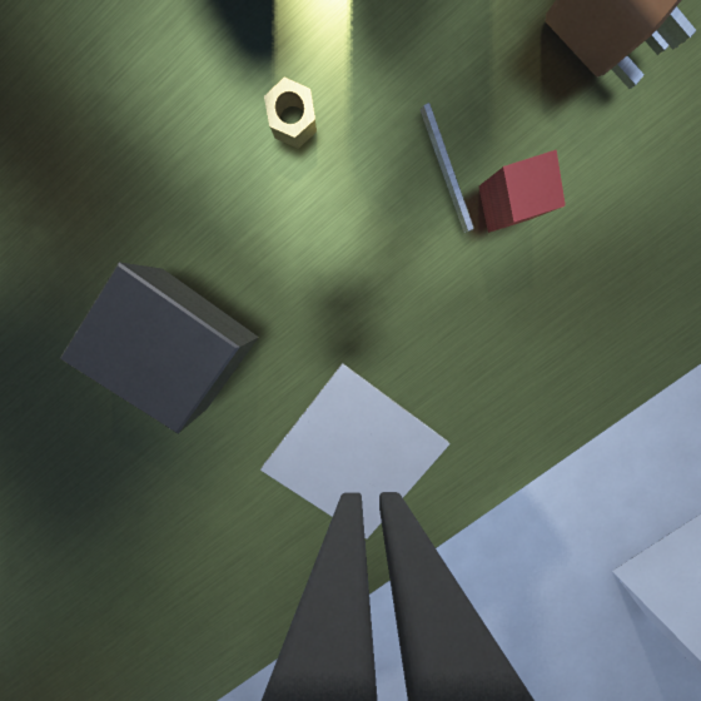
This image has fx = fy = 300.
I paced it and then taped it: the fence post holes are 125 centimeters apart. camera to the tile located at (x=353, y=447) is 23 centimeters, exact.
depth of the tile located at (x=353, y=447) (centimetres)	23
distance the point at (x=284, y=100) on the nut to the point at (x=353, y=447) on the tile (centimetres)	24
